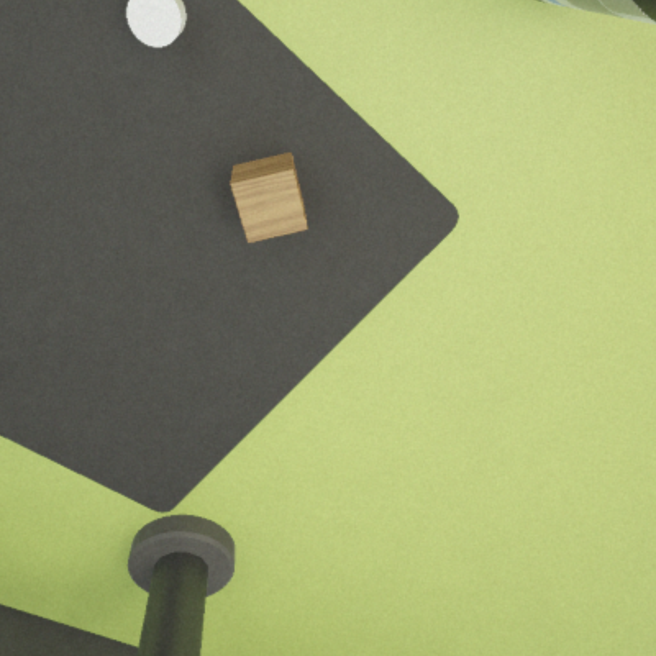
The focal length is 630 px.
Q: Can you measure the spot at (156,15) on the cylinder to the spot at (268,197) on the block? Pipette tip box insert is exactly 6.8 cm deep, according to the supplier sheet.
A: 10.1 cm
